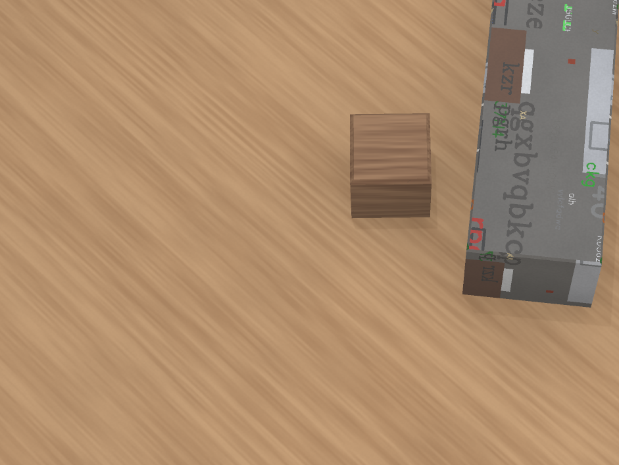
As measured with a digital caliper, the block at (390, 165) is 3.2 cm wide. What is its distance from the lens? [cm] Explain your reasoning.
Actual size = 3.2 cm, as given
Endpoints: (350, 165), (430, 165)
Size in pixels = 430 - 350 = 80 px
Focal length ≈ 1730 px
Distance = focal length * actual size / size in pixels = 1730 * 3.2 / 80 = 69.2 cm
